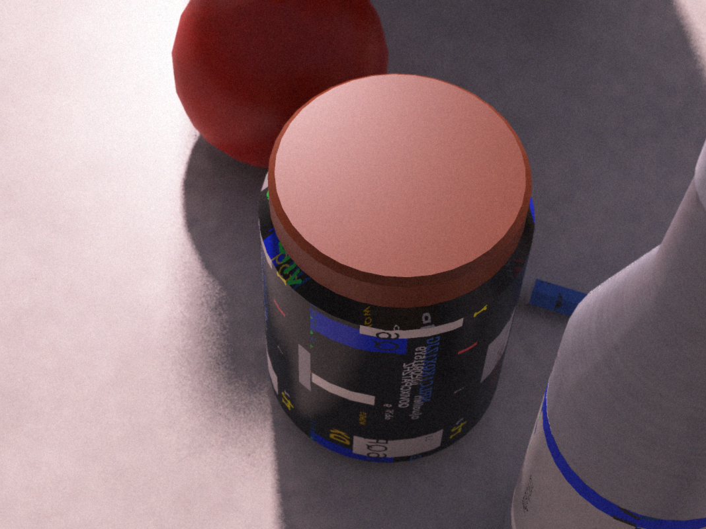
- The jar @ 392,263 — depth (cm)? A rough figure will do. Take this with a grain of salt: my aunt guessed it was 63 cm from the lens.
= 37
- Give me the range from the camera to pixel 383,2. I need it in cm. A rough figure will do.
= 58
